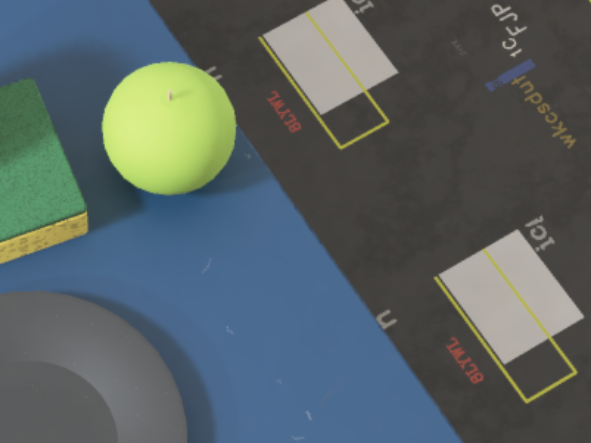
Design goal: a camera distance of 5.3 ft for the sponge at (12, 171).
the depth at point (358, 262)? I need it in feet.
~6.6 ft

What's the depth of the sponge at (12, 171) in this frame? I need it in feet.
~4.3 ft

